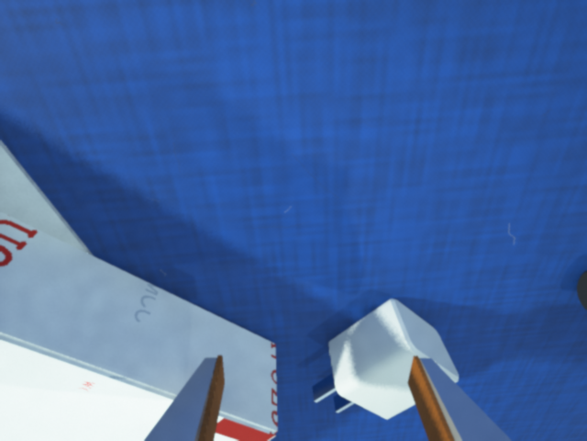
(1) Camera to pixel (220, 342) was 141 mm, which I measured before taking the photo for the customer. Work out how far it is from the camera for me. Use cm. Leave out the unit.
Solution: 14.1
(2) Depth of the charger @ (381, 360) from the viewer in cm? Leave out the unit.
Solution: 13.5
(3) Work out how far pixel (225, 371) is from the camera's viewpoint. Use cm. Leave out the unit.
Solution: 13.3
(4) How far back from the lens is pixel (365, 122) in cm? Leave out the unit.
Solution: 10.9
